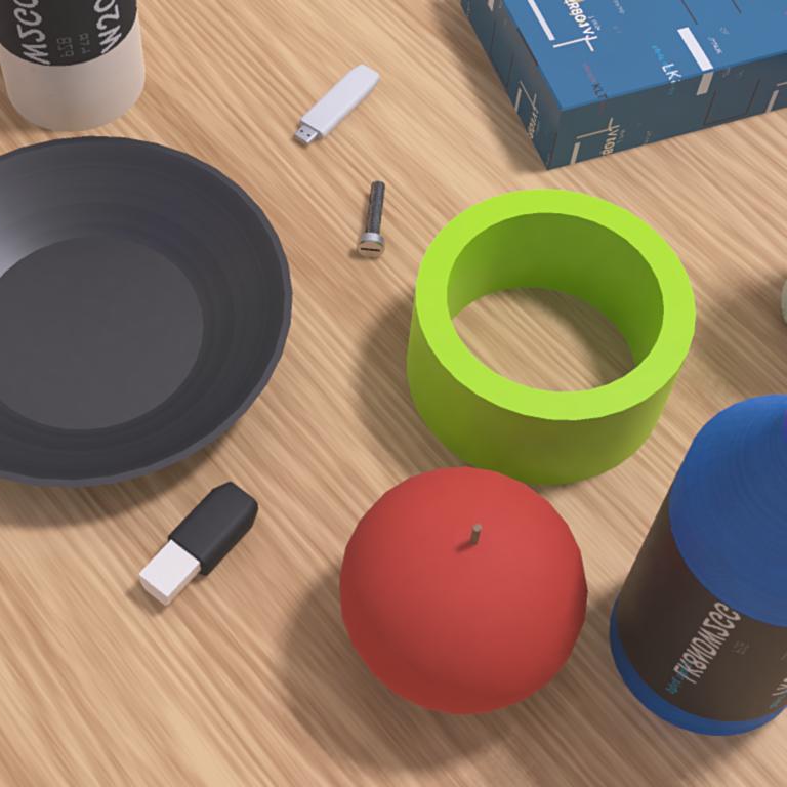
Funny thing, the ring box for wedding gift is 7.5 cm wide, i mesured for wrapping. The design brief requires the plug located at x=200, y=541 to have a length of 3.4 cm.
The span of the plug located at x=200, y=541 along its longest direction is 4.9 cm.
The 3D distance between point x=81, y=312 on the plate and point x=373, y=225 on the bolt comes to 12 cm.
